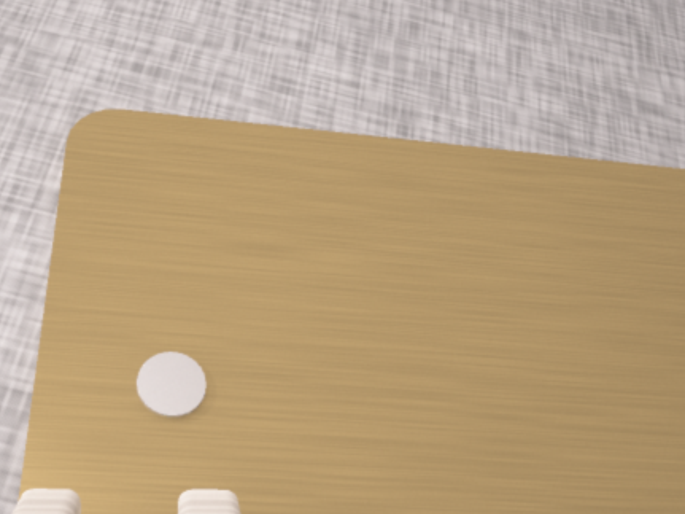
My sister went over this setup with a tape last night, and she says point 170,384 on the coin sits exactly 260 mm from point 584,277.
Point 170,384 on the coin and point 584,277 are 260 mm apart.
